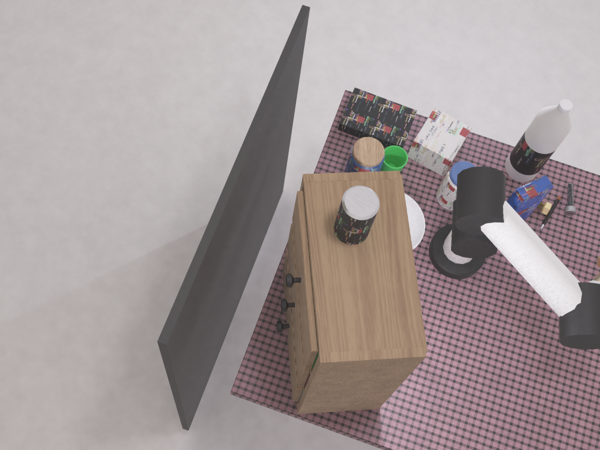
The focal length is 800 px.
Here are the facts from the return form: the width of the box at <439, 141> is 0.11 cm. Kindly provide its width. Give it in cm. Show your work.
0.11 cm can't be right, so I'll go by the picture.
Distance ≈ 204.9 cm
Opposite edges: (419, 131), (457, 152)
Size in the image = sqrt((457 - 419)^2 + (152 - 131)^2) = 43 px
Actual size = distance * size in the image / focal length = 204.9 * 43 / 800 = 11.0 cm
